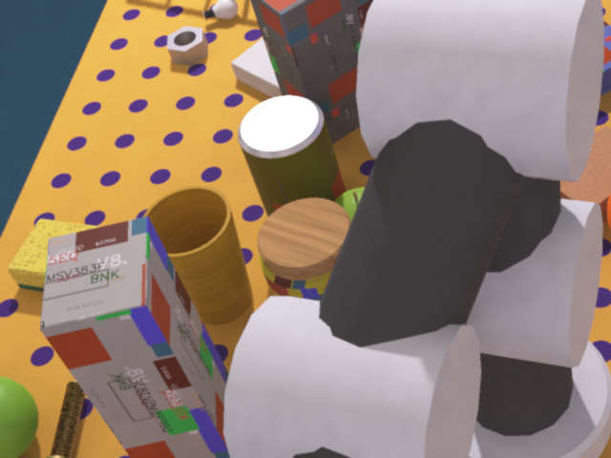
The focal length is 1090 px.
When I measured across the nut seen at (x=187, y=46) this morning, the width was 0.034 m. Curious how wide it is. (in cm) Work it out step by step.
Real size ≈ 3.4 cm (given)
No estimate is needed, so the answer is 3.4 cm.
